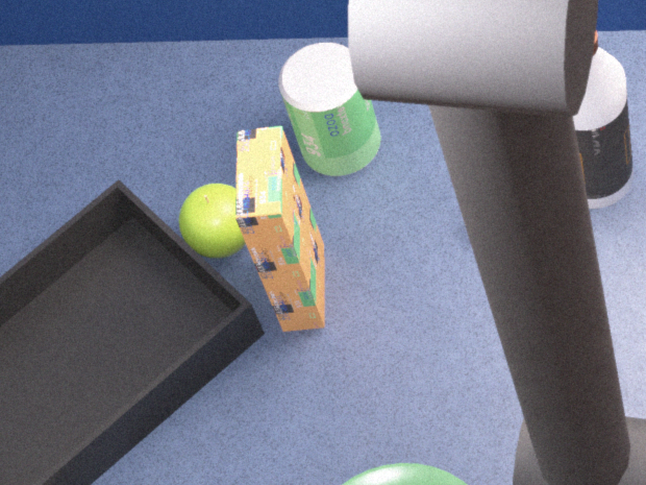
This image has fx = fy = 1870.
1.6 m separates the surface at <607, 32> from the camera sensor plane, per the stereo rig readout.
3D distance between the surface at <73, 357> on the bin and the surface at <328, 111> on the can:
0.3 m
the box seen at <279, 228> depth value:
1.4 m
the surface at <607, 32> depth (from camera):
1.6 m
